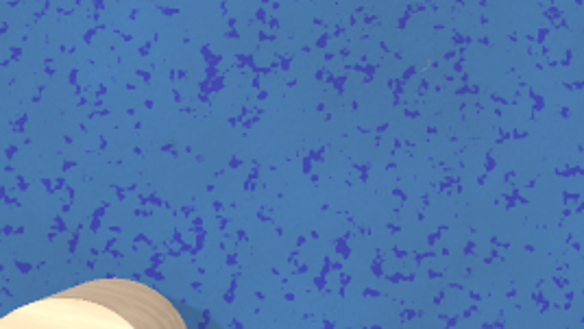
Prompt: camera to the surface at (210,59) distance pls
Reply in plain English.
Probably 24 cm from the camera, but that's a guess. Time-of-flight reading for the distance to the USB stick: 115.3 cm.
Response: 18.6 cm or so.

